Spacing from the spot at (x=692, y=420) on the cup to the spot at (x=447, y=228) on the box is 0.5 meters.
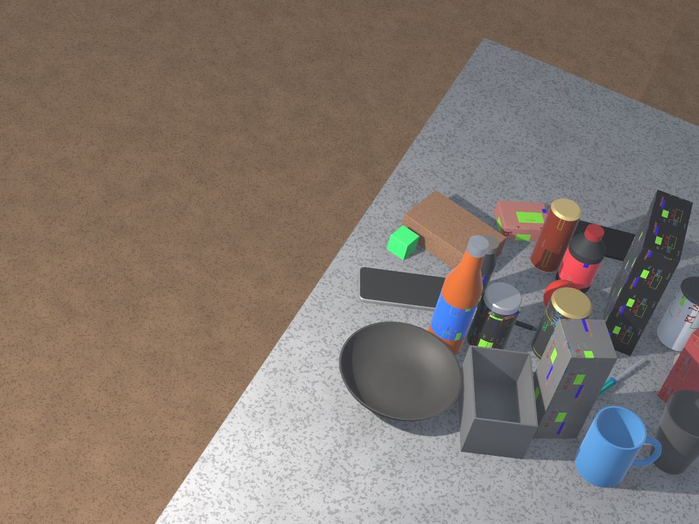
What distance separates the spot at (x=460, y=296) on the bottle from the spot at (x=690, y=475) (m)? about 0.43 meters
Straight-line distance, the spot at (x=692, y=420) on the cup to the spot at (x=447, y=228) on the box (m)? 0.5 meters
